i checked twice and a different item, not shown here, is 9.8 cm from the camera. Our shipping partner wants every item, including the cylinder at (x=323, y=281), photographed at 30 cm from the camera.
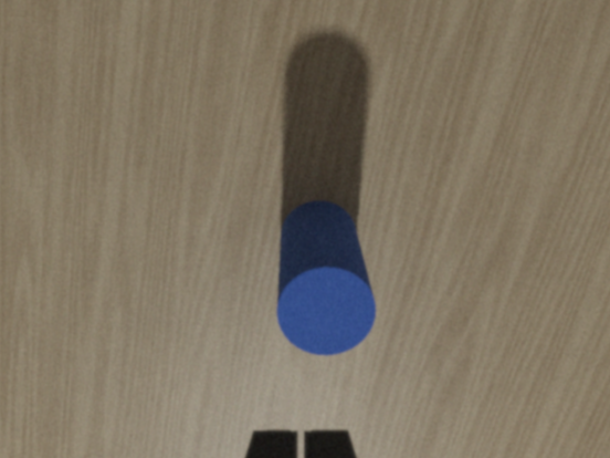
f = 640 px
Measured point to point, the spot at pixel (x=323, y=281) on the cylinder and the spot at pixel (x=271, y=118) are 6.1 cm apart.
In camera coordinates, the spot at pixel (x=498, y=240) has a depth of 20.8 cm.
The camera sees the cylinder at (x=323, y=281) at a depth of 15.5 cm.
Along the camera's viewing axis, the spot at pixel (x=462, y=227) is 20.6 cm out.
